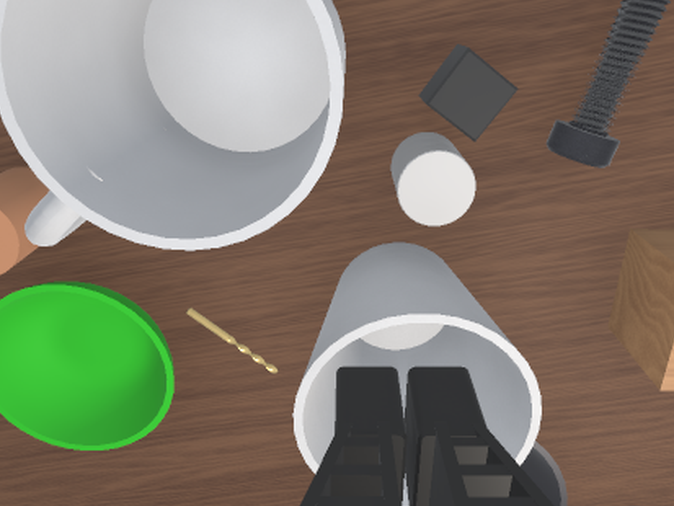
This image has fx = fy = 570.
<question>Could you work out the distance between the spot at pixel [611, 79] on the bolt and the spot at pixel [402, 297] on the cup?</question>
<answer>4.3 inches.</answer>
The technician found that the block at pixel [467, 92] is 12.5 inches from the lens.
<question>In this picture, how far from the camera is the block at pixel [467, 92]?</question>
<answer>12.5 inches.</answer>
